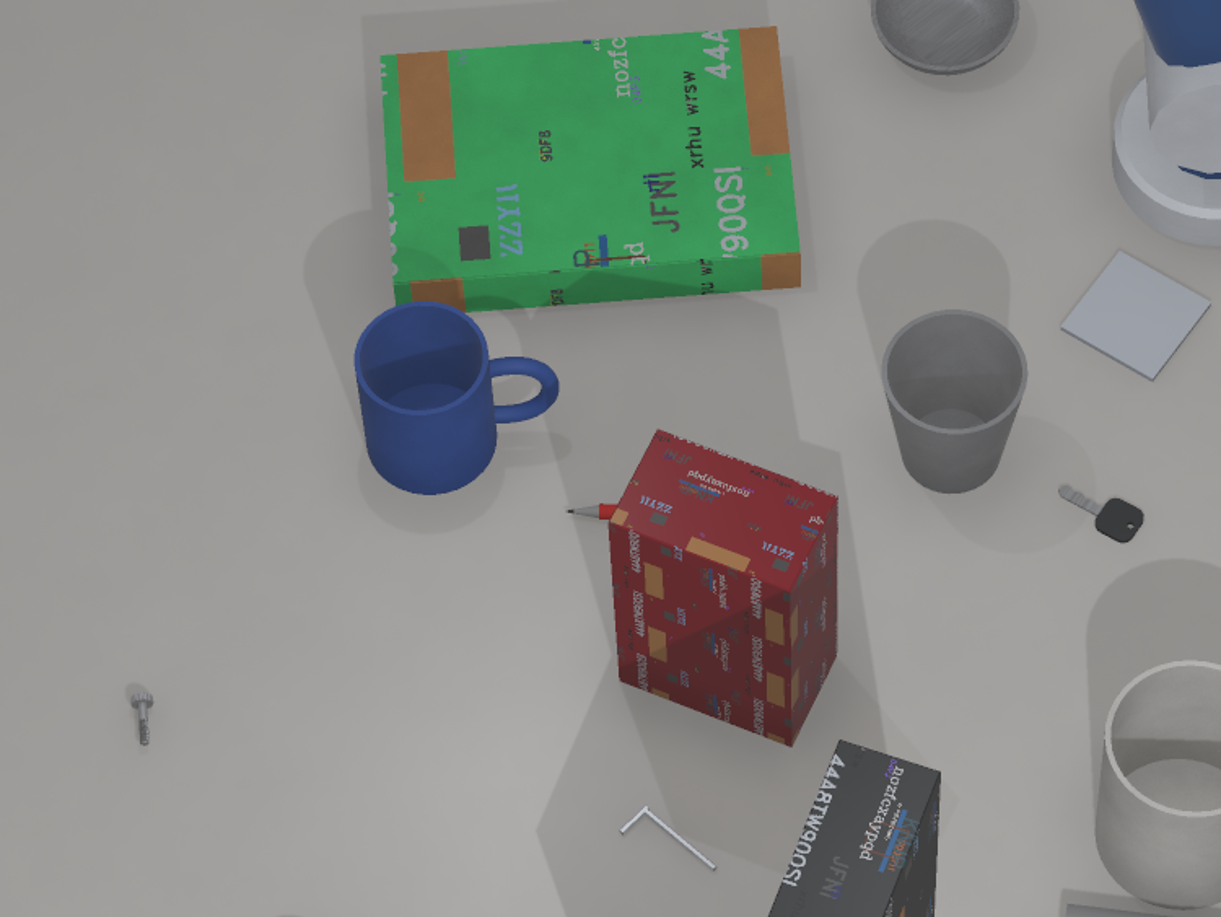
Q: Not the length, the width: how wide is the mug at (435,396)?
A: Roughly 0.3 ft.
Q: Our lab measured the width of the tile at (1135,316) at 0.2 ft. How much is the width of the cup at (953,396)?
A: Roughly 0.3 ft.
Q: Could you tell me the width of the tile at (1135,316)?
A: 0.2 ft.
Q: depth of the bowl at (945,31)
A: Roughly 9.7 ft.
